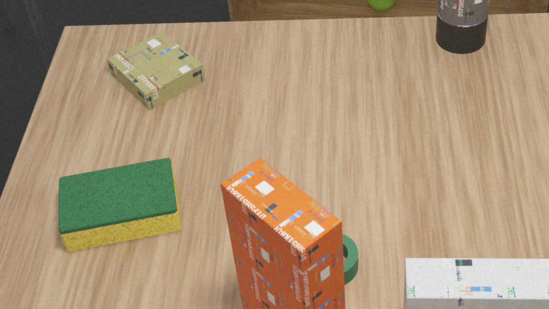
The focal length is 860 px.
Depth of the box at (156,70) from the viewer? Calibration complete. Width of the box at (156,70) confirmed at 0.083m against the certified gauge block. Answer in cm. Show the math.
Real size ~ 8.3 cm (given)
Endpoints: (124, 86), (188, 52)
Apparent size = sqrt((188 - 124)**2 + (86 - 52)**2) = 72 px
Depth = focal length * real size / apparent size = 860 * 8.3 / 72 = 99.1 cm
